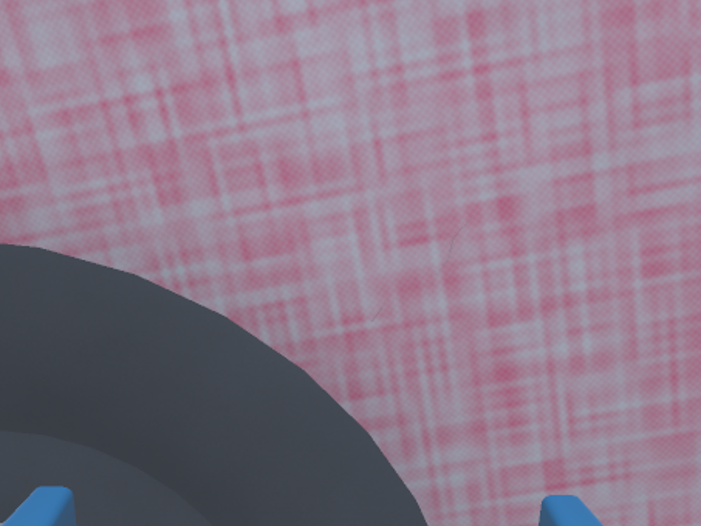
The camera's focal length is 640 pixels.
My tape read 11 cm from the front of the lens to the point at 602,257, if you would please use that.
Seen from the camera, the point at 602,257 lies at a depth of 11 cm.
